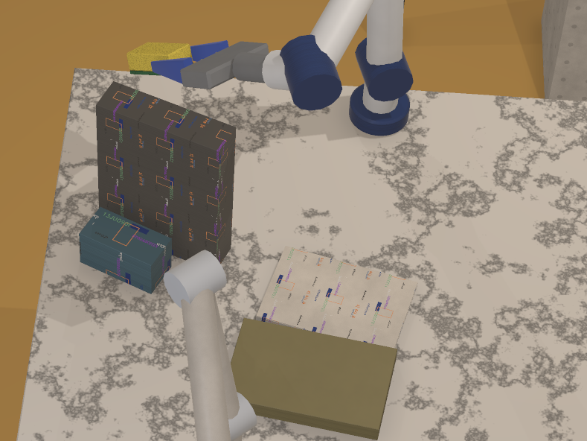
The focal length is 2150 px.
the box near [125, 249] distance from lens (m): 3.28
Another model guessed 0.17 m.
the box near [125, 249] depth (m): 3.28
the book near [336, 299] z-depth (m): 3.31
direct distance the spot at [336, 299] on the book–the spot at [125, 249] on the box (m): 0.33
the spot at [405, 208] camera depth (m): 3.45
